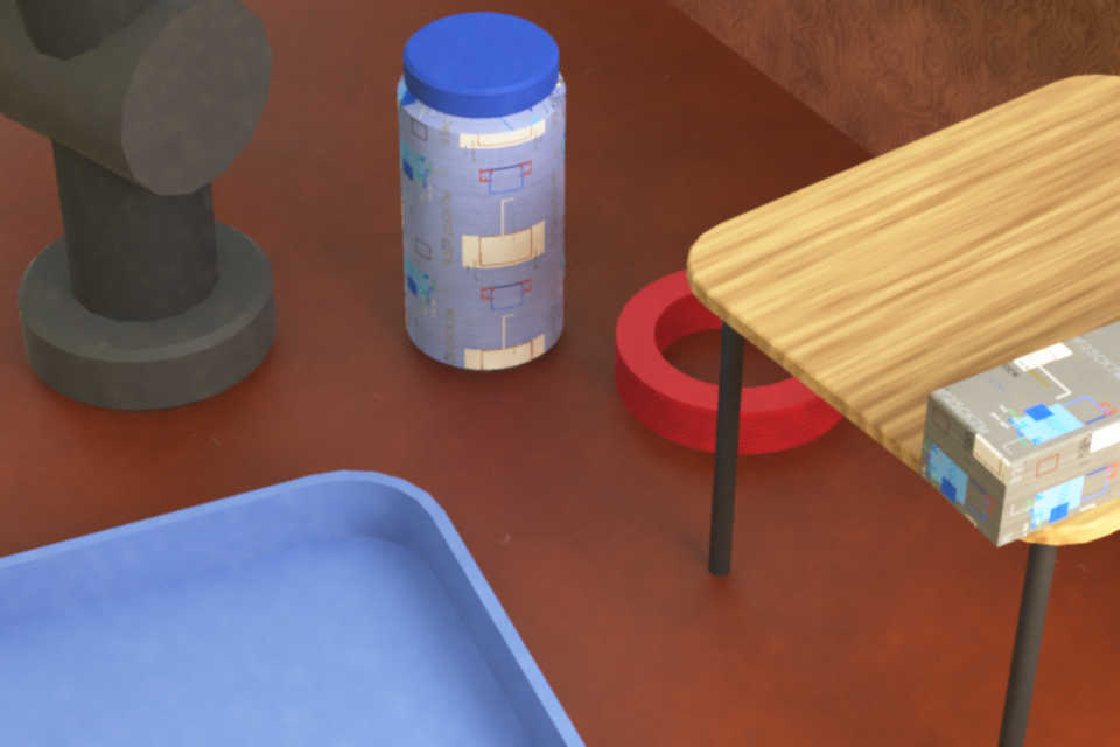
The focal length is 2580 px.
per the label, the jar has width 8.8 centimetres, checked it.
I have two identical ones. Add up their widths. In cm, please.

17.6 centimetres.

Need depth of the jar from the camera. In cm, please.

137 centimetres.

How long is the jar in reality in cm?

19.9 centimetres.

